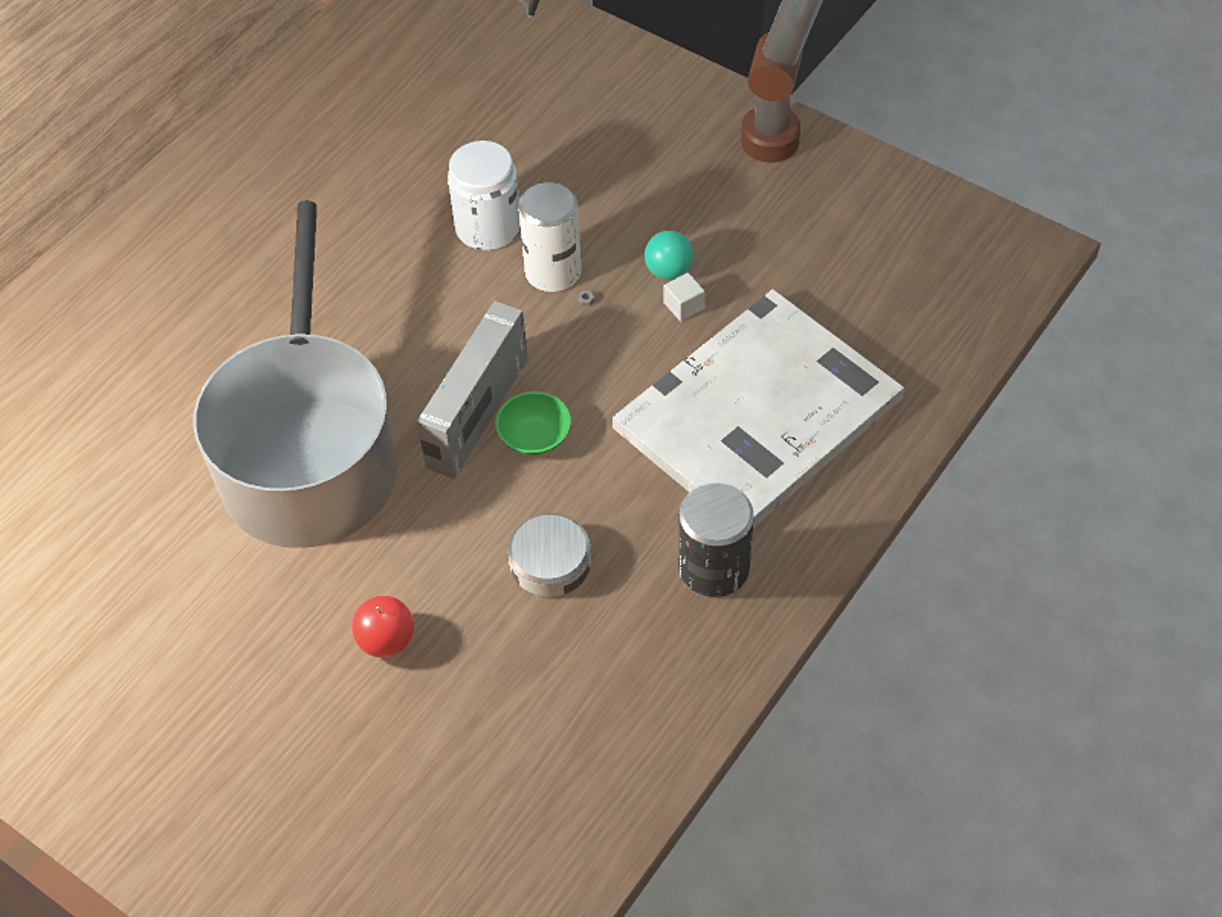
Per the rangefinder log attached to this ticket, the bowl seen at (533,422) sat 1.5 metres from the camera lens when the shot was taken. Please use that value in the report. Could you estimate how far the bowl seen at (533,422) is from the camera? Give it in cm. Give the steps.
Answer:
Depth = 150.0 cm (your figure)
No estimate is needed, so the answer is 150.0 cm.
